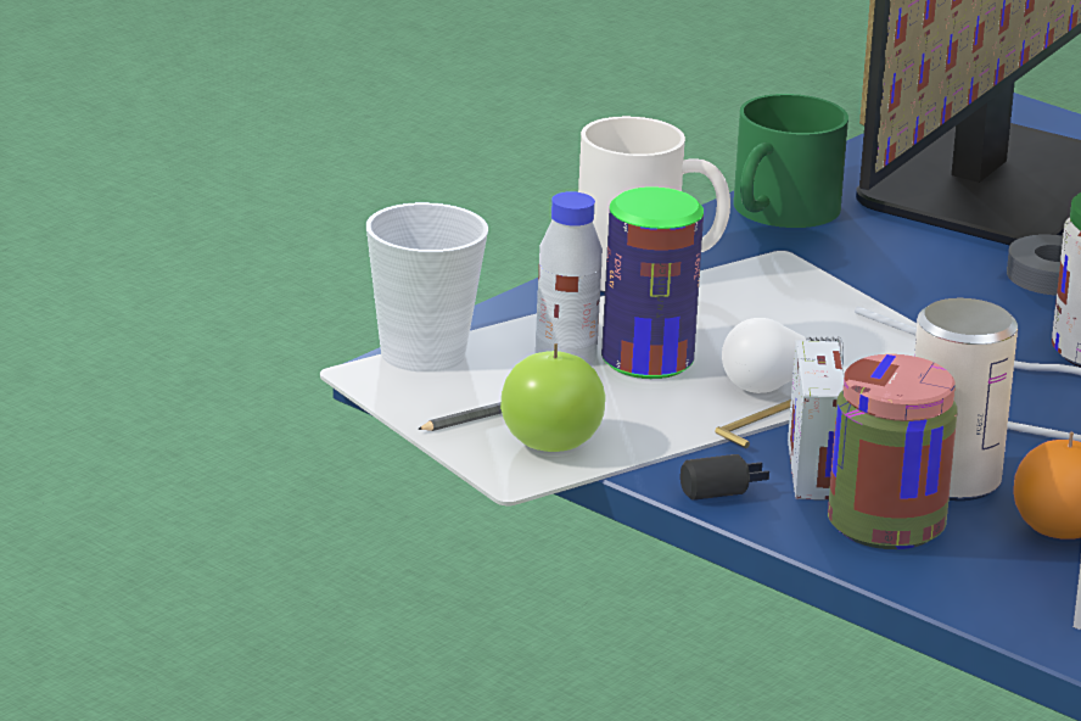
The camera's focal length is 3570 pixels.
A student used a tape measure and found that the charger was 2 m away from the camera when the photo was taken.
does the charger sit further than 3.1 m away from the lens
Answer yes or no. no
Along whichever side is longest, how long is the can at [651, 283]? 0.11 m
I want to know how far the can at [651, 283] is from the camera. 2.11 m
